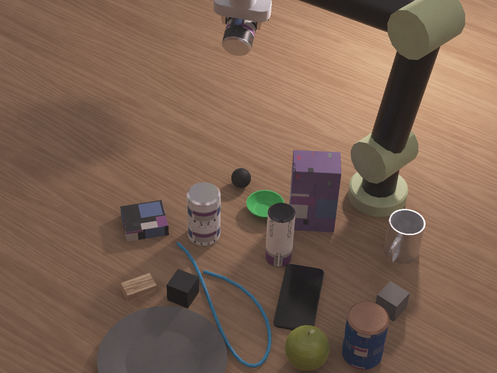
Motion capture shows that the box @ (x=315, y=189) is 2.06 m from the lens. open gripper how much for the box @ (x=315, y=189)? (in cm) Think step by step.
Distance from the camera: about 206.0 cm (given)
Endpoints: (290, 189), (338, 192)
Apparent size = sqrt((338 - 290)^2 + (192 - 189)^2) = 48 px
Focal length: about 960 px
True size = distance from the camera * apparent size / focal length = 206.0 * 48 / 960 = 10.3 cm
